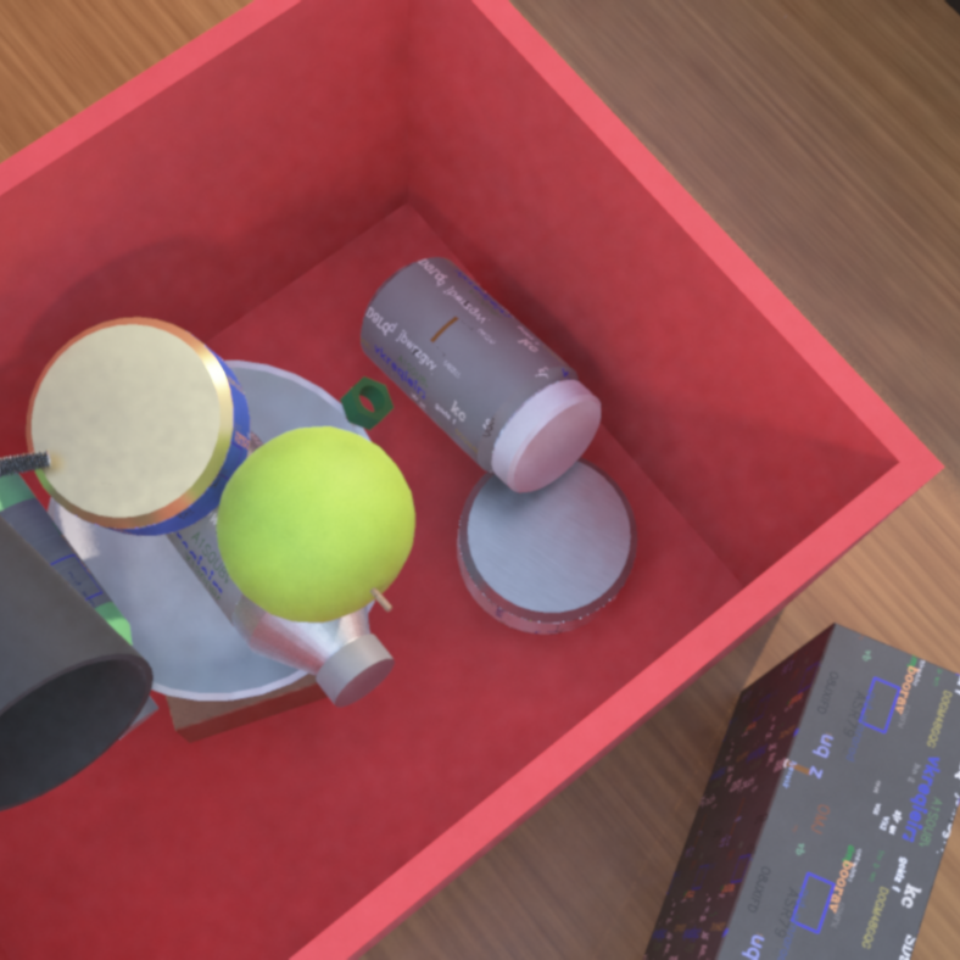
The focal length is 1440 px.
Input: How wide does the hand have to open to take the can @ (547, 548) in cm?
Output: My estimate is 8.5 centimetres.
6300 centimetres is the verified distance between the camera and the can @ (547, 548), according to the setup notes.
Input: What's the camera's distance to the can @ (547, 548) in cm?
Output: It looks closer to 67.7 centimetres, so I'd double-check that 6300 centimetres.
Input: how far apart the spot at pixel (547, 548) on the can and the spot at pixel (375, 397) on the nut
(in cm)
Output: Around 11.1 centimetres.
